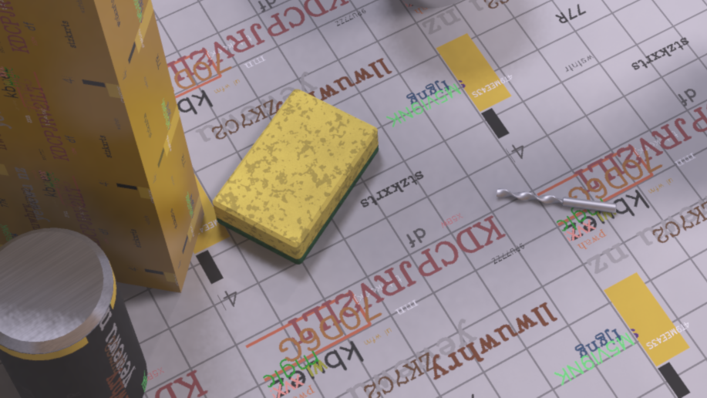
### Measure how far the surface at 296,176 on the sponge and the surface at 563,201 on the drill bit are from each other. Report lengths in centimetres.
approximately 15.4 centimeters

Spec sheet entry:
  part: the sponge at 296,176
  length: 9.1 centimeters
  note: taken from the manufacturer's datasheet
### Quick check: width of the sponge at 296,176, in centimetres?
approximately 6.1 centimeters

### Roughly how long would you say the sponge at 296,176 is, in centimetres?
9.1 centimeters

